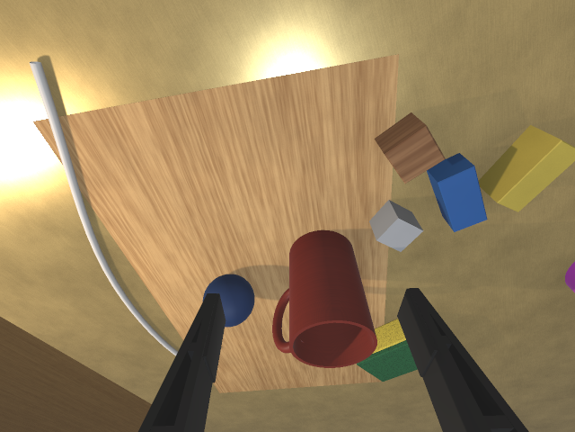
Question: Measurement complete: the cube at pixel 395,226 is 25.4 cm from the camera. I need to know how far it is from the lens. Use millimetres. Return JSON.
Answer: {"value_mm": 254}

